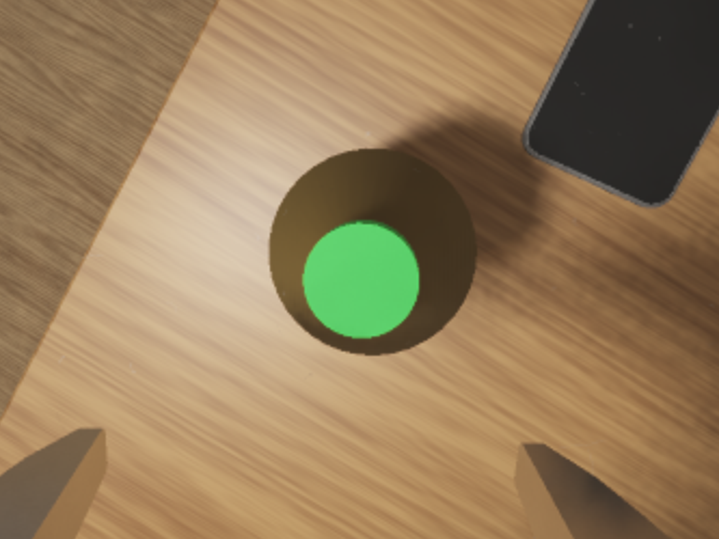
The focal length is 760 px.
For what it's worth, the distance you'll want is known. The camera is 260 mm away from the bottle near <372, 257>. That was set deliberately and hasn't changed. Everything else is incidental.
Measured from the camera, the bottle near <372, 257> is 260 mm away.
